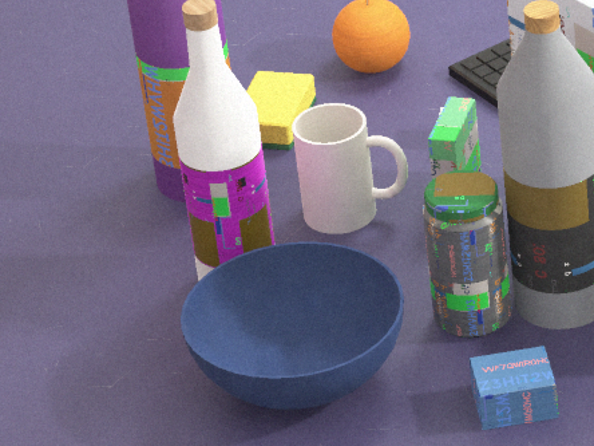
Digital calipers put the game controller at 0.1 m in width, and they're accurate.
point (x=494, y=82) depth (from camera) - 3.1 m
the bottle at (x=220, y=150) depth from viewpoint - 2.8 m
